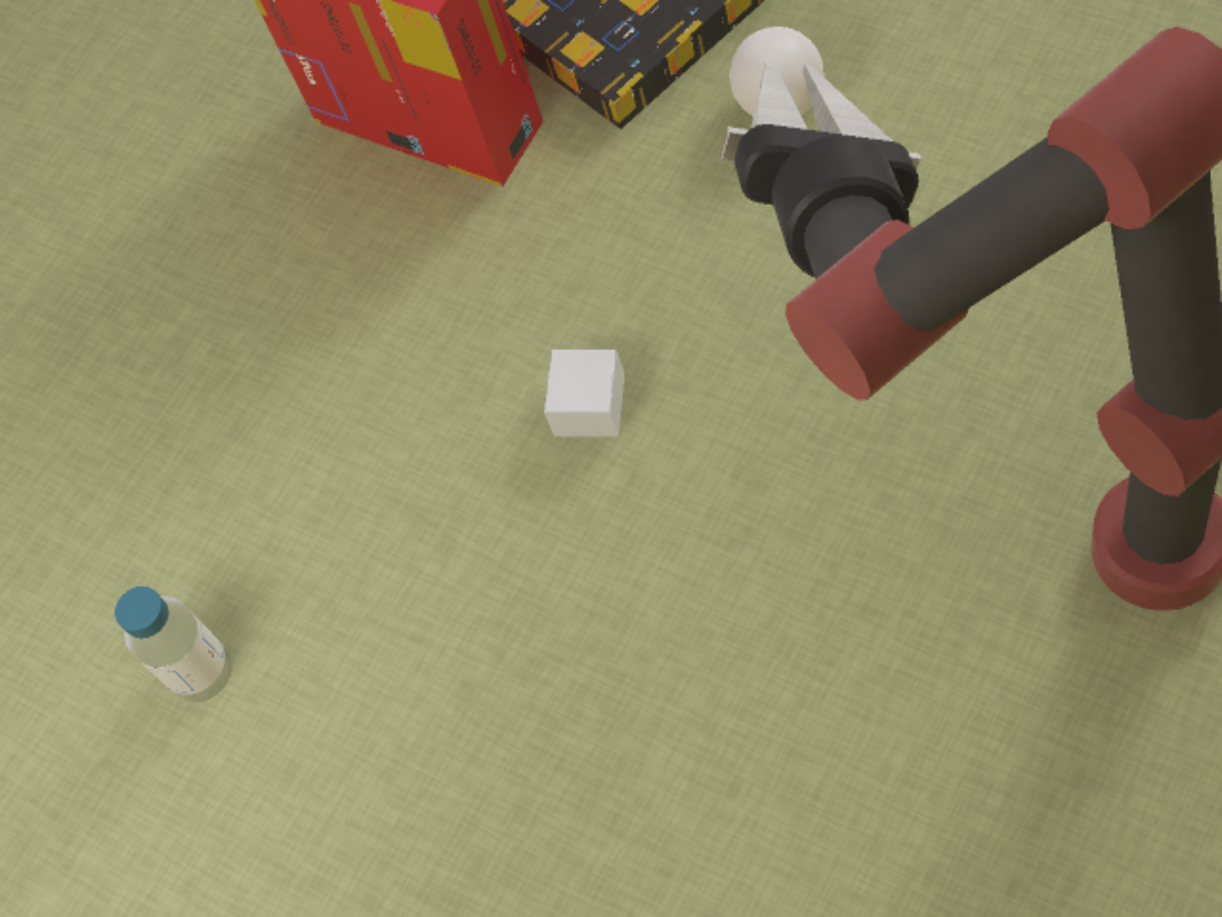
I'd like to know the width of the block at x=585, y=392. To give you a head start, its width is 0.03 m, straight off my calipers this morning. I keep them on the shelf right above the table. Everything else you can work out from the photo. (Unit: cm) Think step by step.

Actual size = 3.0 cm (as stated)
There's nothing to calculate: the width is 3.0 cm.
